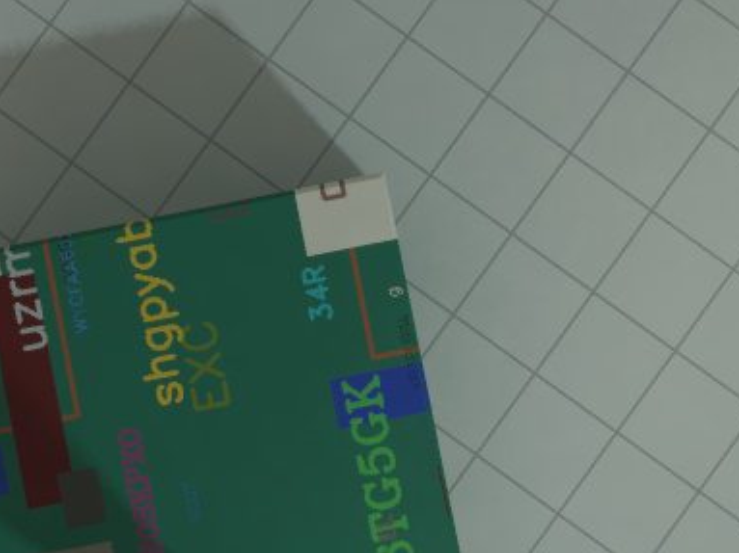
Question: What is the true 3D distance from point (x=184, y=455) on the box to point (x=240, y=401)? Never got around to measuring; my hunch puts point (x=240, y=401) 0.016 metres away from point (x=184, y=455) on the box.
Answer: 0.011 metres

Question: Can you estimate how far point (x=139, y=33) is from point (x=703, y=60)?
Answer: 0.102 metres

